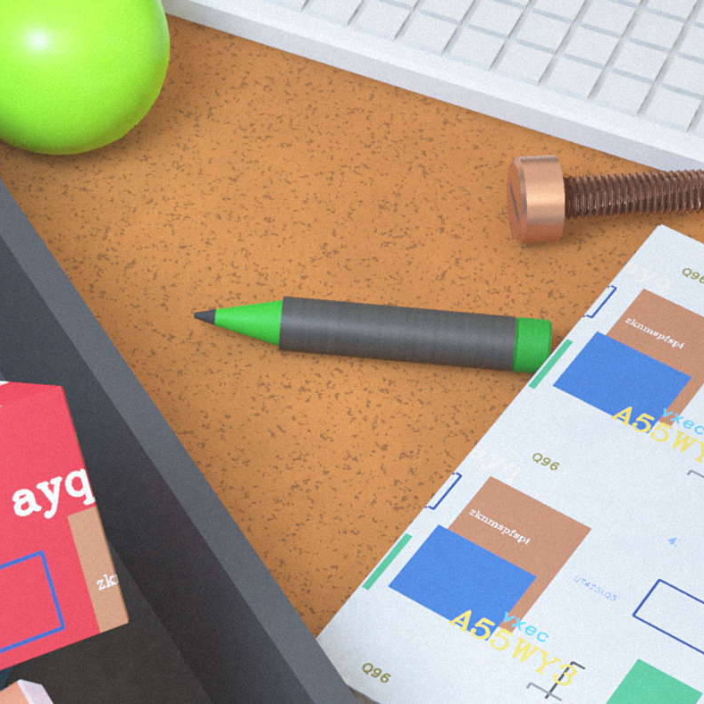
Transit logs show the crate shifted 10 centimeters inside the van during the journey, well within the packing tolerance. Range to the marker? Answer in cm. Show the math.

True size ≈ 1.8 cm
Endpoints: (370, 358), (374, 304)
Apparent size = √((374 − 370)² + (358 − 304)²) = 54 px
Focal length ≈ 2660 px
Depth = focal length × true size ÷ apparent size = 2660 × 1.8 ÷ 54 = 88.7 cm
